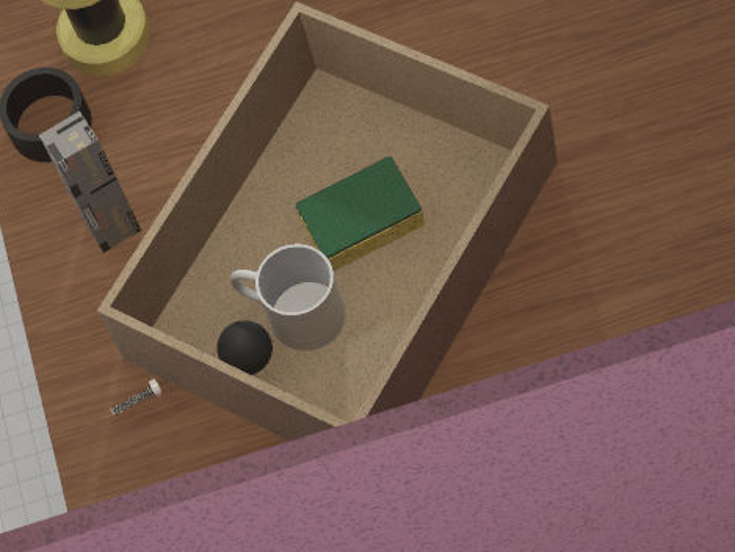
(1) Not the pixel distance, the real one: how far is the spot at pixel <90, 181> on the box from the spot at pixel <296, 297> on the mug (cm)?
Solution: 25 cm.
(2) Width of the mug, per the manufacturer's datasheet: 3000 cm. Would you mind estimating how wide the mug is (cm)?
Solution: That 3000 cm doesn't fit this picture. I'd estimate 11 cm.
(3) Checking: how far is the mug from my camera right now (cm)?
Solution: 249 cm.
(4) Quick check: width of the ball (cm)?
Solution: 6 cm.
